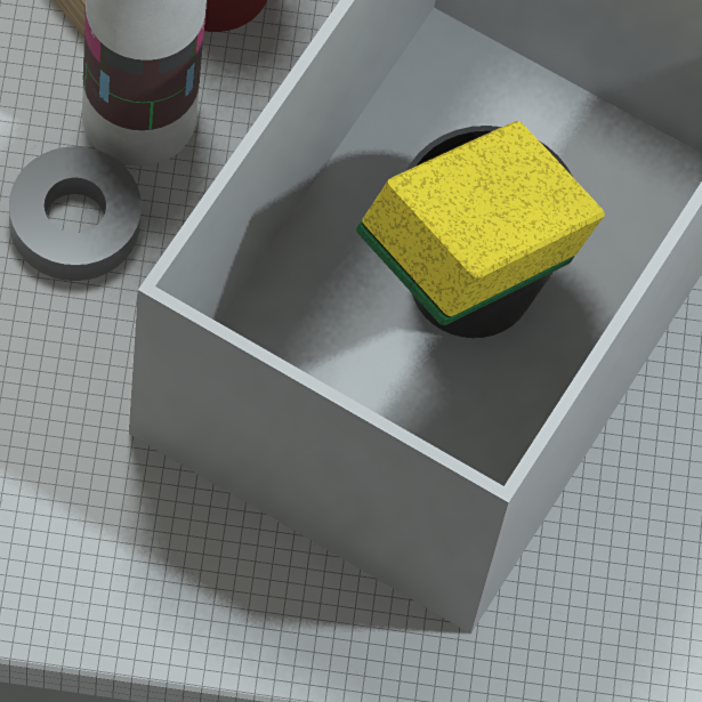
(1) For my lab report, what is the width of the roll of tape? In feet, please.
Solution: approximately 0.2 ft
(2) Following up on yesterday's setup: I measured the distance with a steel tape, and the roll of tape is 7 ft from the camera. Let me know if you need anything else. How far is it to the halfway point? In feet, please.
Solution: 3.5 ft
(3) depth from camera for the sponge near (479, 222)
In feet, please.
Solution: approximately 6.4 ft
